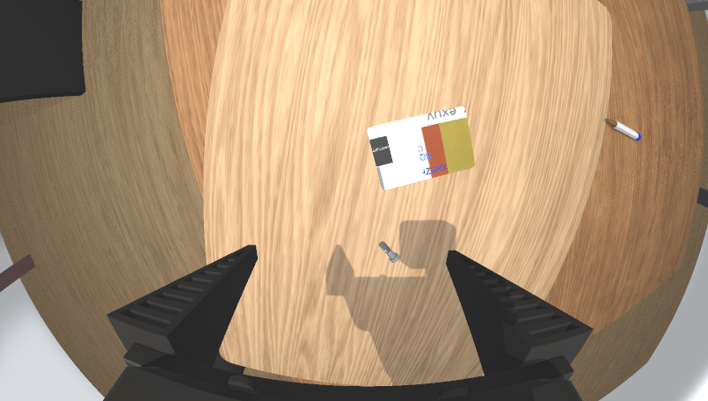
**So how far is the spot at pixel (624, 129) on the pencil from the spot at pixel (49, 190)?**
Roughly 268.9 cm in a straight line.

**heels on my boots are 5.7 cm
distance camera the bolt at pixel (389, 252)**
Close to 23.7 cm.

